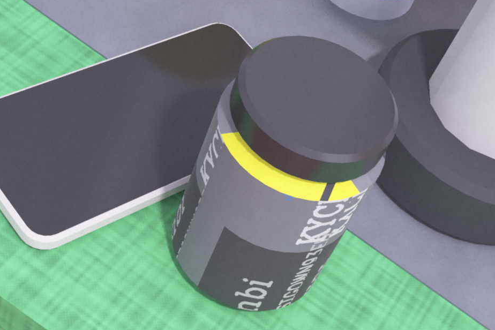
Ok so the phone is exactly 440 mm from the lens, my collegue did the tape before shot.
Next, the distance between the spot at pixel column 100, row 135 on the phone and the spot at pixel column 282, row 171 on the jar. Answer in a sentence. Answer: The Euclidean distance from the spot at pixel column 100, row 135 on the phone to the spot at pixel column 282, row 171 on the jar measures 115 mm.
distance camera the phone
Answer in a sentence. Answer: In camera coordinates, the phone has a depth of 440 mm.
